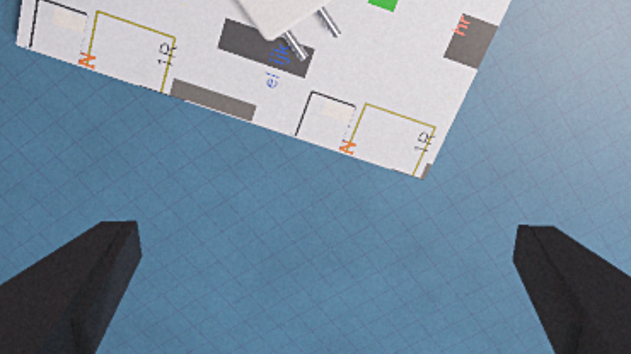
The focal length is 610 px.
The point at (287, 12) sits 26.7 cm from the camera.
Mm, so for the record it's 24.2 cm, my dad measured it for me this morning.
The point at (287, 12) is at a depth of 24.2 cm.
